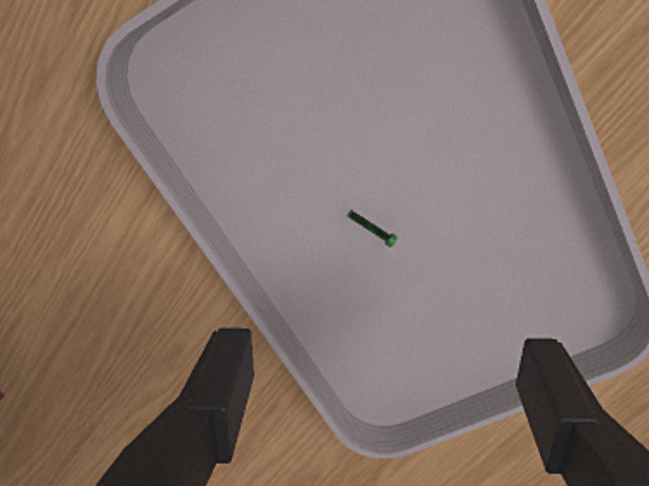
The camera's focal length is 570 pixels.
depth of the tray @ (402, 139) 24.2 cm.
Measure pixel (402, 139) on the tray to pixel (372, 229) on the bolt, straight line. Estimated: 4.2 cm.
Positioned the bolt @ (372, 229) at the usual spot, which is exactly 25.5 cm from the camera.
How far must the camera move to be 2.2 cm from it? That comes to 23.3 cm.
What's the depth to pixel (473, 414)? 27.9 cm from the camera.
